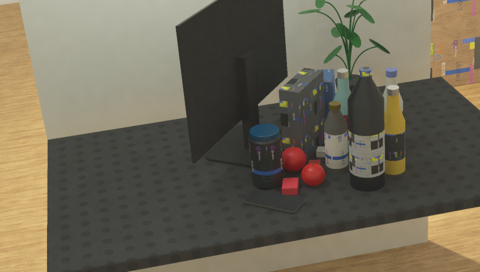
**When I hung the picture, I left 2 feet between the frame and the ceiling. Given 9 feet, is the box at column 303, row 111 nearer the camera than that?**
Yes.

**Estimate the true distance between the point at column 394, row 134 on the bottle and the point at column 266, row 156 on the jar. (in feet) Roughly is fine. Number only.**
1

